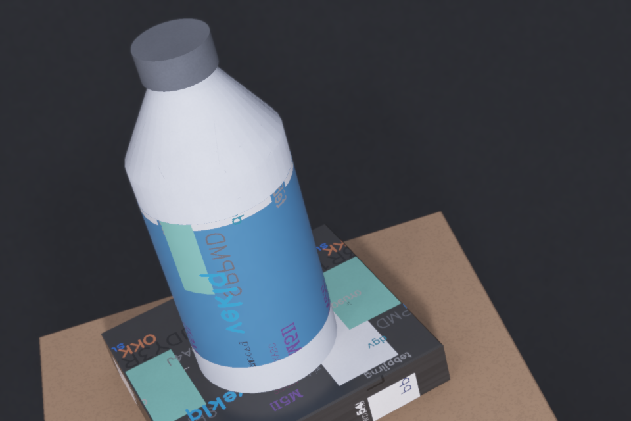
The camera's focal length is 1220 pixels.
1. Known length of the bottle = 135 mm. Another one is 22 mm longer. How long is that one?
It works out to 157 mm.
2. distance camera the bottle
387 mm.
